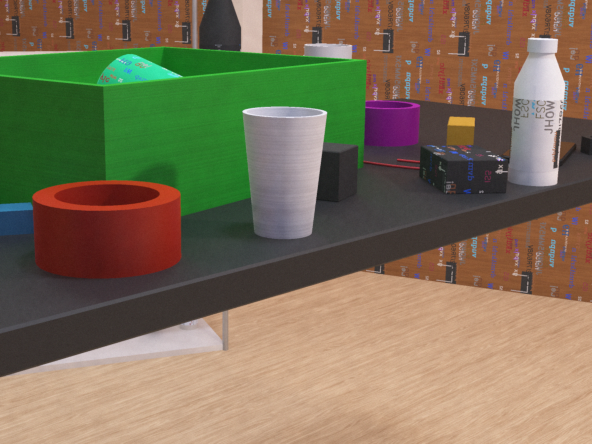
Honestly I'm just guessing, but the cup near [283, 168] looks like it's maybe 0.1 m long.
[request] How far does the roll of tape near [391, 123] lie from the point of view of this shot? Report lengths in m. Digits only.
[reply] 1.252
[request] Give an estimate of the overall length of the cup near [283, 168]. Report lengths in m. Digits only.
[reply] 0.114
